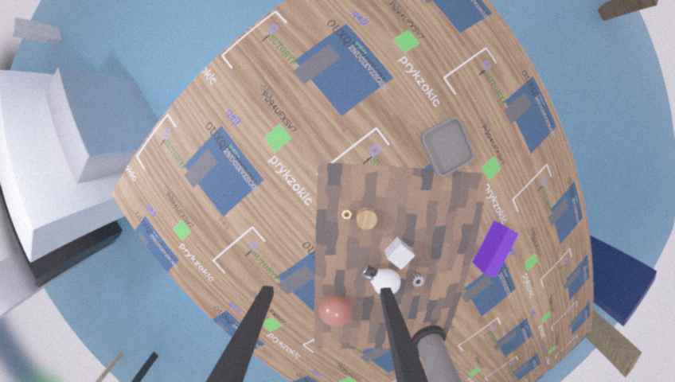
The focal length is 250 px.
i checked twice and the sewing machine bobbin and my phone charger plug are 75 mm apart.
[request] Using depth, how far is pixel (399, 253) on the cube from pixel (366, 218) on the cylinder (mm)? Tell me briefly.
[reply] Somewhere around 89 mm.
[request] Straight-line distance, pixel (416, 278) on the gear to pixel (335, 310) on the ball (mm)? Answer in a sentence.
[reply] My estimate is 175 mm.
